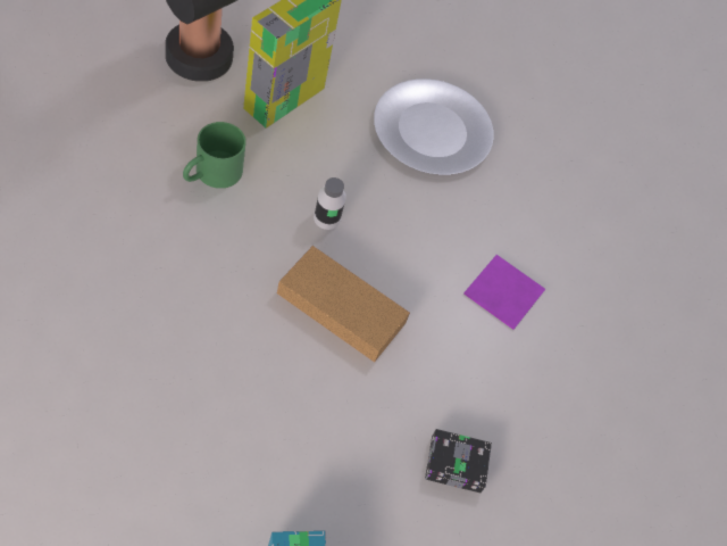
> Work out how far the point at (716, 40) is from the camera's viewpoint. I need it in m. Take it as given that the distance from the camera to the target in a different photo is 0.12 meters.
2.05 meters
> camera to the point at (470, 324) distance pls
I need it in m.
1.6 meters
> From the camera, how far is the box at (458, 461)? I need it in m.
1.44 meters
